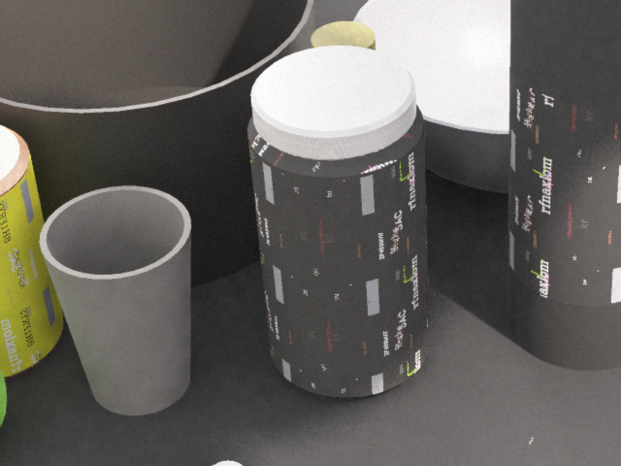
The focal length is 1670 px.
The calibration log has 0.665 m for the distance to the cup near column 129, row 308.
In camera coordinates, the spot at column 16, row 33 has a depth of 0.854 m.
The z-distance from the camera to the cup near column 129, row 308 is 0.665 m.
